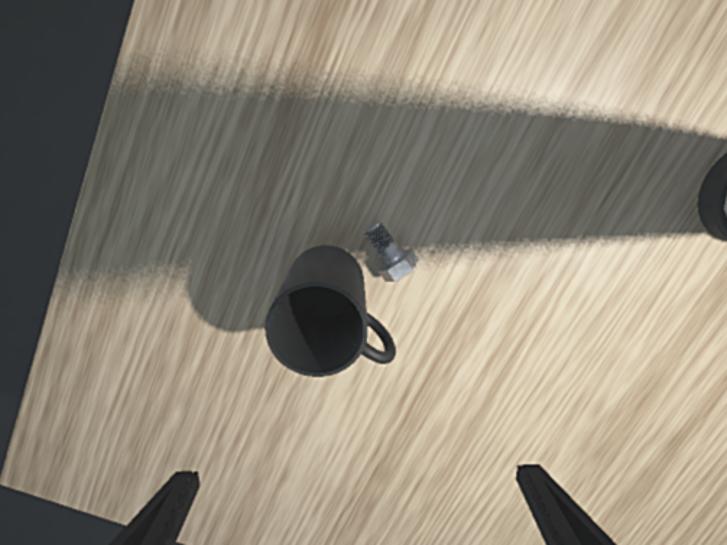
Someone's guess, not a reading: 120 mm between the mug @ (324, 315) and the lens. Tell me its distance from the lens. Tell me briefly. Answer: 410 mm from the camera.
